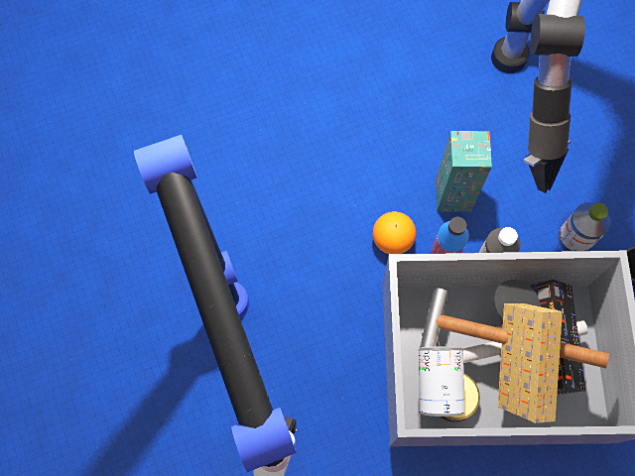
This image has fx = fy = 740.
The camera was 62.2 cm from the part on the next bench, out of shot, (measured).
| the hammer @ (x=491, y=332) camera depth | 125.5 cm |
